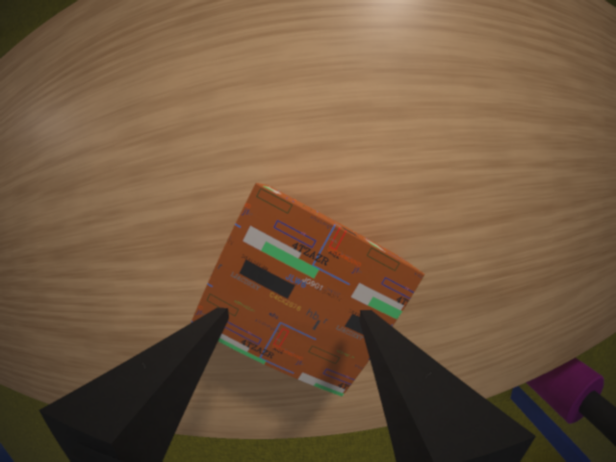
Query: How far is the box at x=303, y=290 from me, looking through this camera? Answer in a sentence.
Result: Its depth is about 17.5 centimeters.
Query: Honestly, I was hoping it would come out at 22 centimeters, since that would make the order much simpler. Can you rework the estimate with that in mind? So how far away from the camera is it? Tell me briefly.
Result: 17.5 centimeters.
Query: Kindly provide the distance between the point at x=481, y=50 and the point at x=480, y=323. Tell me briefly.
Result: Estimated: 26.1 centimeters.
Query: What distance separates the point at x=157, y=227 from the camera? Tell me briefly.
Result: 22.3 centimeters or so.
